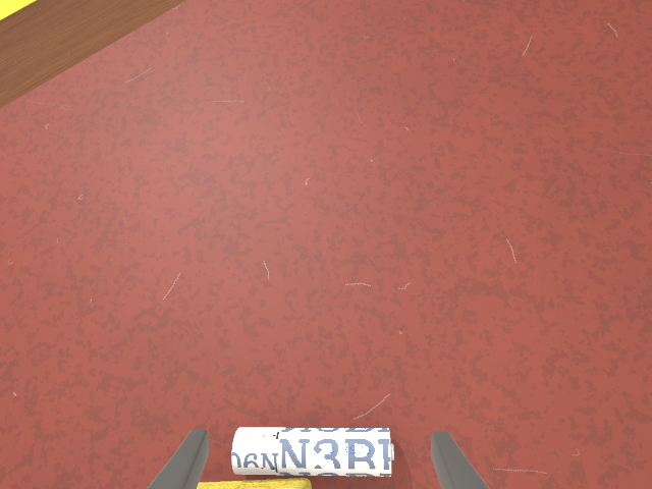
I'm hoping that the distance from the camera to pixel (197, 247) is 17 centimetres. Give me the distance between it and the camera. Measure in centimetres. 24
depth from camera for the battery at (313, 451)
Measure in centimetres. 18.2
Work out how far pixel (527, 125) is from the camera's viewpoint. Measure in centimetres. 24.6
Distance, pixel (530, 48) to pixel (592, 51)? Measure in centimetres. 3.4
